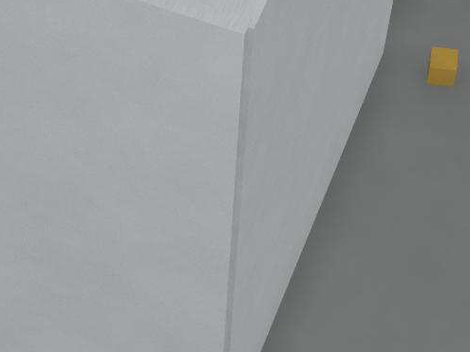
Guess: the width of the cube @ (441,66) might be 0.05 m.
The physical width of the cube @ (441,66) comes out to 0.03 m.
